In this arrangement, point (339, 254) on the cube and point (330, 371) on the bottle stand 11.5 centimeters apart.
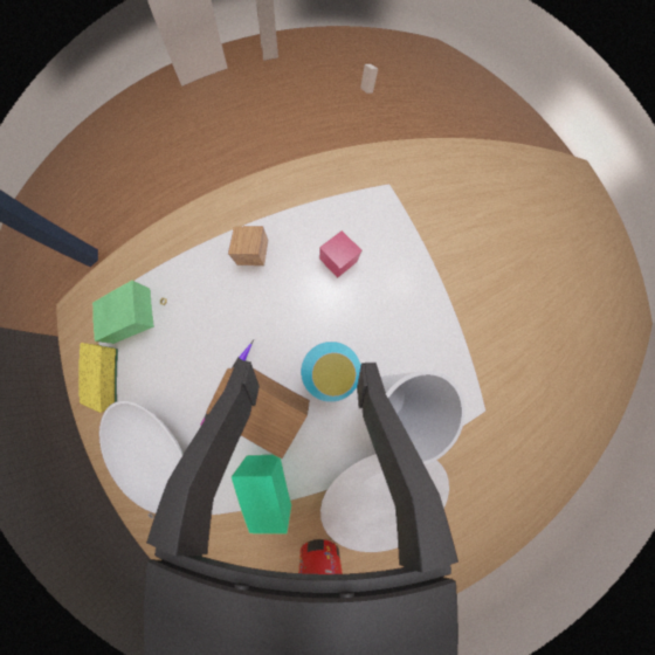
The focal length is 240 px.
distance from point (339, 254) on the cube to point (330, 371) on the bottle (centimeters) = 11.5
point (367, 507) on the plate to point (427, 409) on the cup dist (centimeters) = 13.2
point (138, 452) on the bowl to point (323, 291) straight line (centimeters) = 28.9
